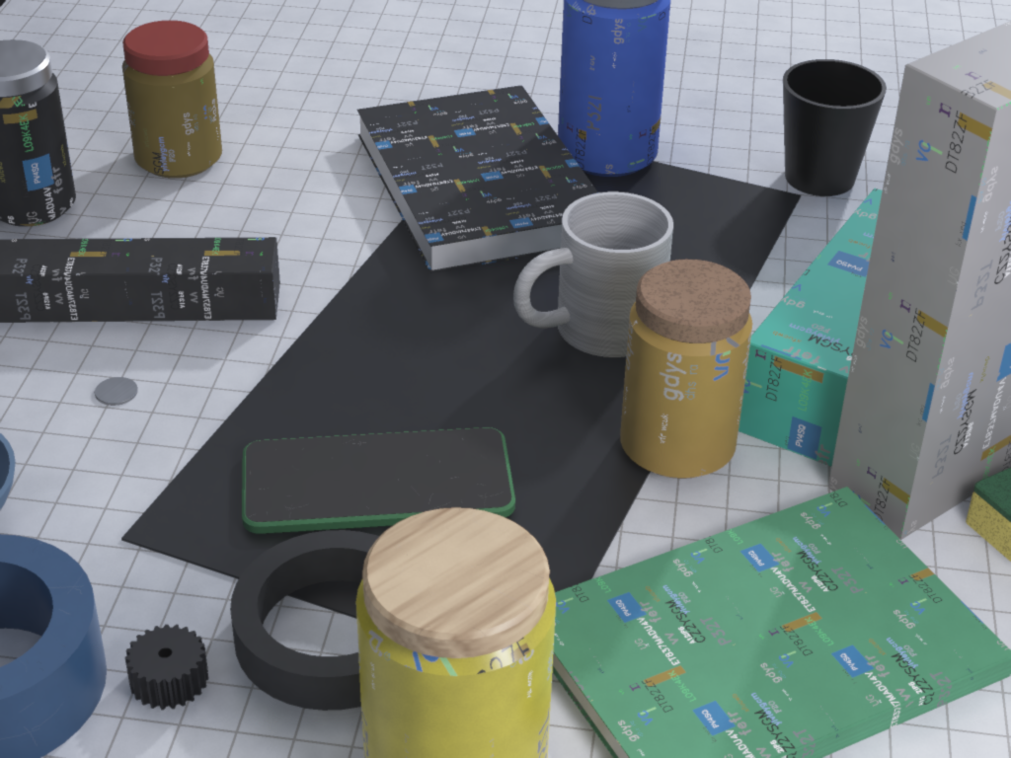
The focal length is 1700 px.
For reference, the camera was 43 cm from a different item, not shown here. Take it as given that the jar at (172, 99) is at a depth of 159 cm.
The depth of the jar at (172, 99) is 159 cm.
